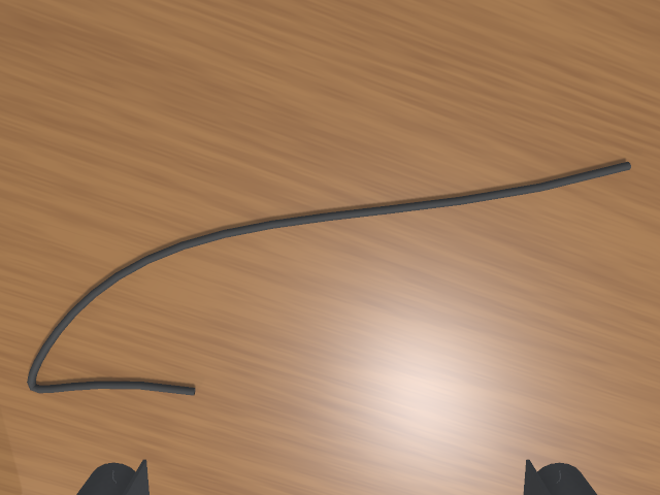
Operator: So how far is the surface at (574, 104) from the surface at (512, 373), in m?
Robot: 0.151 m
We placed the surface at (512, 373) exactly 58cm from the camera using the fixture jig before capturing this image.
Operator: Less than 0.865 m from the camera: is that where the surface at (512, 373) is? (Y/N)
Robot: Y
